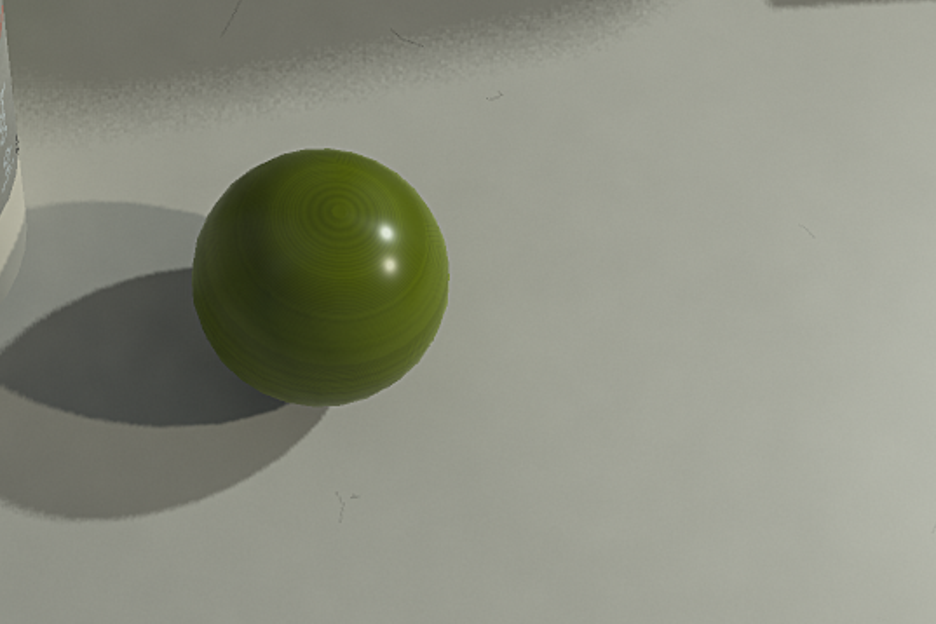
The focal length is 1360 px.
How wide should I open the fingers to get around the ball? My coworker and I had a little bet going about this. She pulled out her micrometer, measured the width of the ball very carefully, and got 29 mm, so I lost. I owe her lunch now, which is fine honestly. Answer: 29 mm
